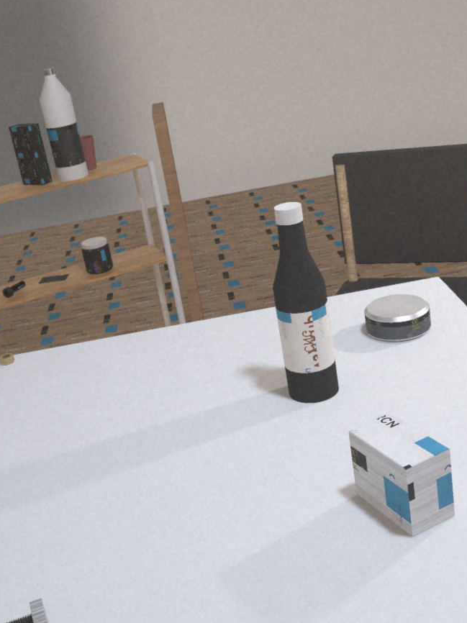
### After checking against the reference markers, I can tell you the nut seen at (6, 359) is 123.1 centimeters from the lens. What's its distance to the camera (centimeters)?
123.1

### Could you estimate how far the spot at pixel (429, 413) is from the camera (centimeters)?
92.7

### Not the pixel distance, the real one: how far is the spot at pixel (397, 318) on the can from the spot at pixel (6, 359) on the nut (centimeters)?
56.4

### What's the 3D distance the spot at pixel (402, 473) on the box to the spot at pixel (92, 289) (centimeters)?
367.1

